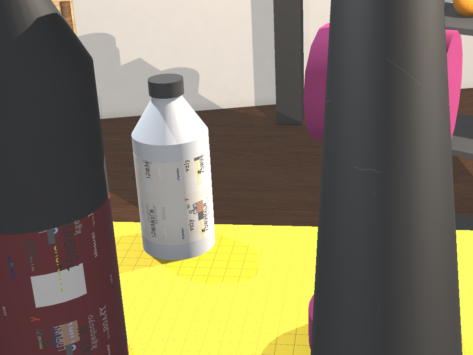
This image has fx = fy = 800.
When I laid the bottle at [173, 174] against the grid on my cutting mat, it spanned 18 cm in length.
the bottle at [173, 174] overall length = 18 cm.
